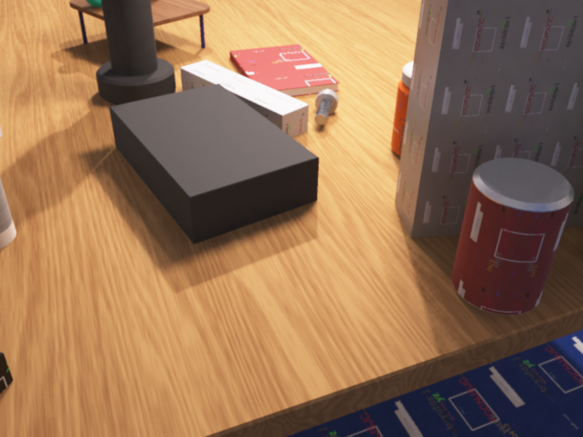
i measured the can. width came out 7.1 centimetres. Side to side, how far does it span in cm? 7.1
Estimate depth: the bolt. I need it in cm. 75.7
